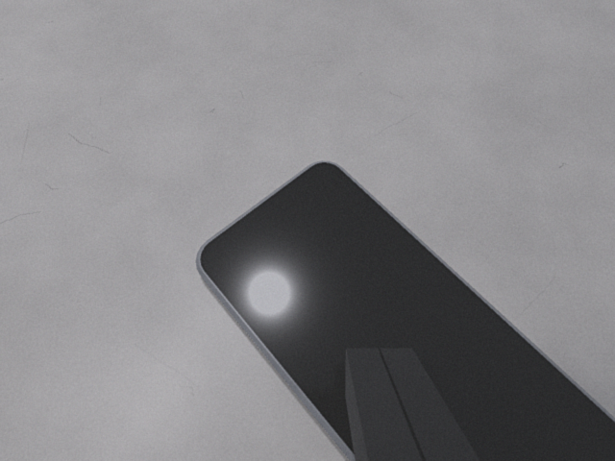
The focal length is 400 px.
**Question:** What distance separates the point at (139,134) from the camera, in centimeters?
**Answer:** Estimated at 17.9 cm.

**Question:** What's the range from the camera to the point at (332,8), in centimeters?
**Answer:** I'd estimate 21.5 cm.

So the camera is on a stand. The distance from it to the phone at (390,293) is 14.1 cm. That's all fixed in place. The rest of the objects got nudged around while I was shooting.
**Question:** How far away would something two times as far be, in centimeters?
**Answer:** That would be 28.2 cm.

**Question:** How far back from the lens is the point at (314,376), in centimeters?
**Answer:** That's 12.9 cm.

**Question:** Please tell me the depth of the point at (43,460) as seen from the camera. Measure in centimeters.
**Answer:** It's 12.6 cm away.

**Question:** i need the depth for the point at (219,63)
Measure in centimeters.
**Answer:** 19.8 cm from the camera.

